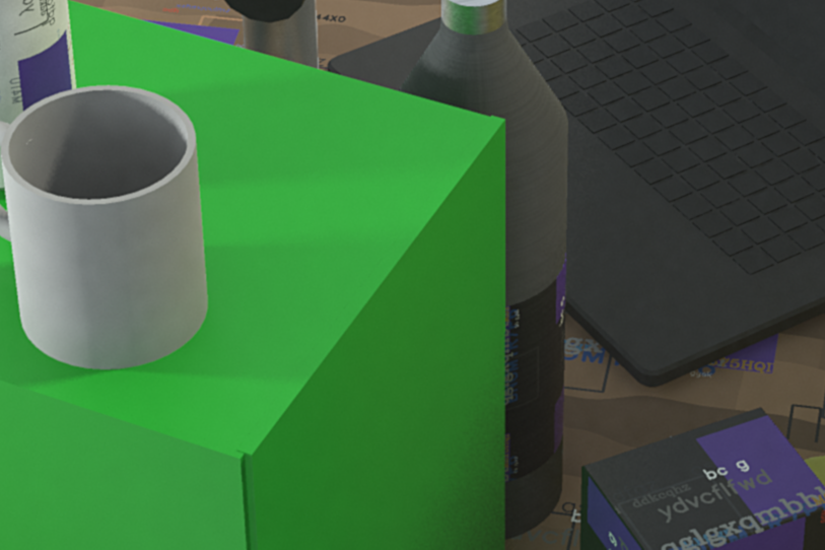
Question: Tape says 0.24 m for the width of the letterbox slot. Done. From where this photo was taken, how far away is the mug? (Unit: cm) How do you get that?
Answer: Actual size ≈ 7.9 cm
Opposite edges: (13, 258), (199, 195)
Size in pixels = √((199 - 13)² + (258 - 195)²) = 196 px
Focal length ≈ 3260 px
Depth = focal length × actual size / size in pixels = 3260 × 7.9 / 196 = 131.4 cm
